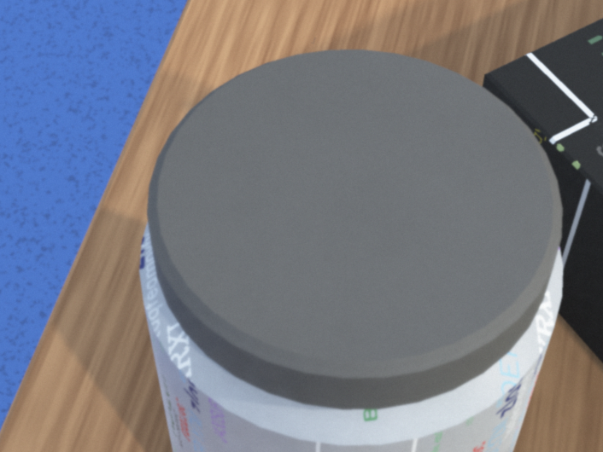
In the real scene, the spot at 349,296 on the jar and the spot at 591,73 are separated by 0.123m, point to point.
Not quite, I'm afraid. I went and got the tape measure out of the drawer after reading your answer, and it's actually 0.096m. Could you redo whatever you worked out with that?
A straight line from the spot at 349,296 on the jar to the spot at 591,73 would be 0.096m long.
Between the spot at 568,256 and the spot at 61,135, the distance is 0.907m.
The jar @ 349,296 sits 0.157m from the camera.
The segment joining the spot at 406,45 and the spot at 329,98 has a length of 0.12m.
